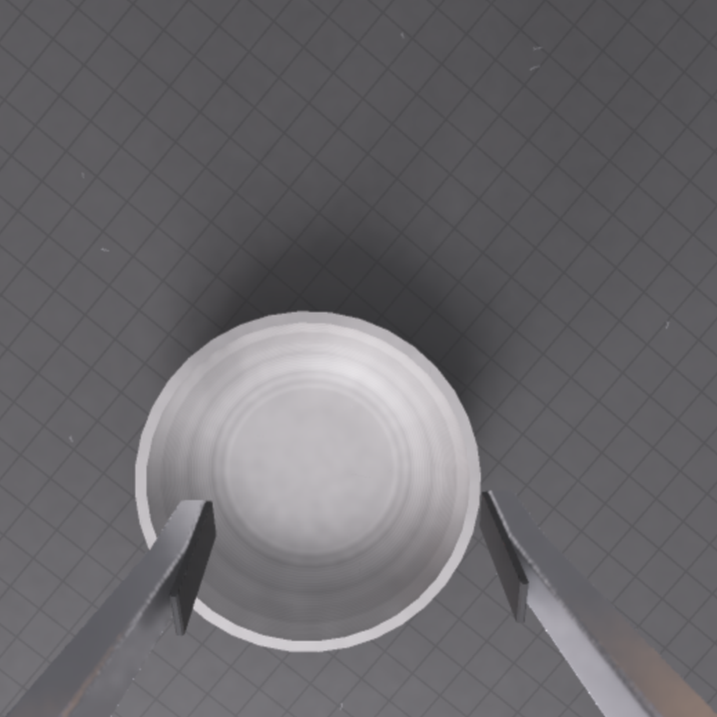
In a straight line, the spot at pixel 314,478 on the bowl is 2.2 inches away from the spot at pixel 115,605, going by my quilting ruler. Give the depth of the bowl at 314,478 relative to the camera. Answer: About 5.2 inches
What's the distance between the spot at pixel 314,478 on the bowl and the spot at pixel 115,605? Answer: 2.2 inches
